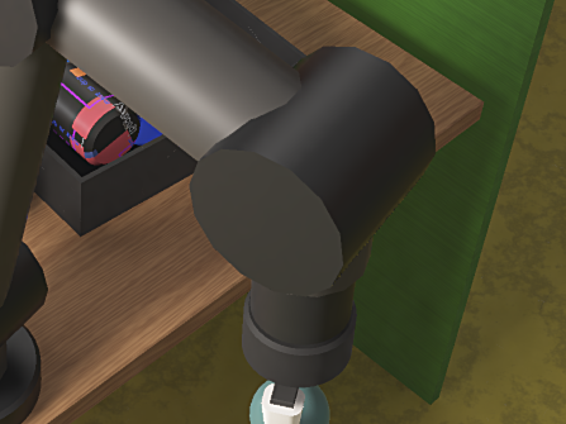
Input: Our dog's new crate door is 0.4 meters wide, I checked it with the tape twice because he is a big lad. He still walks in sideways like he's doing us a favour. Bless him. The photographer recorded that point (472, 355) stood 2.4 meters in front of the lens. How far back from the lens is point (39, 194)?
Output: 1.617 meters
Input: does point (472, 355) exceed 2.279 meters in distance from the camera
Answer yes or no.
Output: yes
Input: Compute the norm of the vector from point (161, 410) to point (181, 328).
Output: 0.765 meters
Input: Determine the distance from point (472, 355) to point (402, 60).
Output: 0.717 meters
